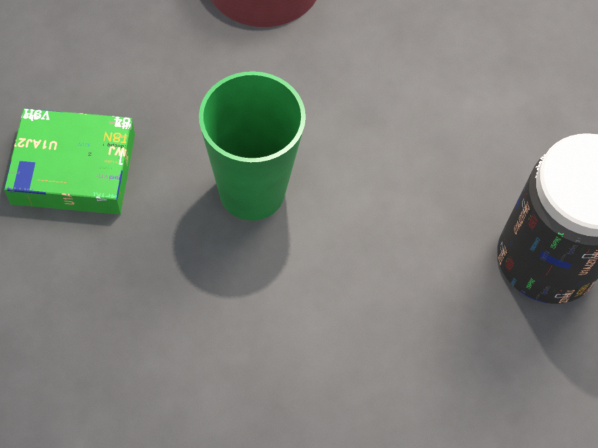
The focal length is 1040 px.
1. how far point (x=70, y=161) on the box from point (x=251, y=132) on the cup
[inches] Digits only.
5.6
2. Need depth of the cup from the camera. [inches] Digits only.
31.4
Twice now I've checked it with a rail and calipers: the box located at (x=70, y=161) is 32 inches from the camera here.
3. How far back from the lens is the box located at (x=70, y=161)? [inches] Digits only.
32
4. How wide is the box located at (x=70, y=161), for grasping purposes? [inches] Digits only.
3.6
